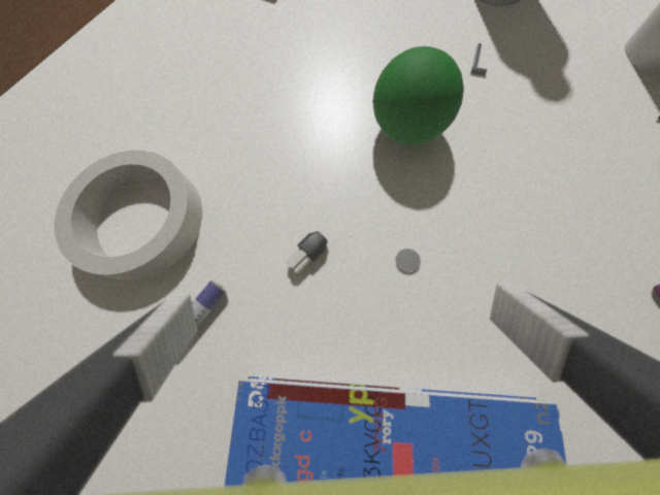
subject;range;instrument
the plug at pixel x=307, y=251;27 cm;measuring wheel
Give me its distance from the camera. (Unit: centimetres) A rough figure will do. 27
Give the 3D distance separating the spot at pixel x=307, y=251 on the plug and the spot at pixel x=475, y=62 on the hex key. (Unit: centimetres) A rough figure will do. 30
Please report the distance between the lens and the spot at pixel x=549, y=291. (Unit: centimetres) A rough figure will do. 27
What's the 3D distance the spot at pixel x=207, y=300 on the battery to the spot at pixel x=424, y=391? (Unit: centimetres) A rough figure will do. 21
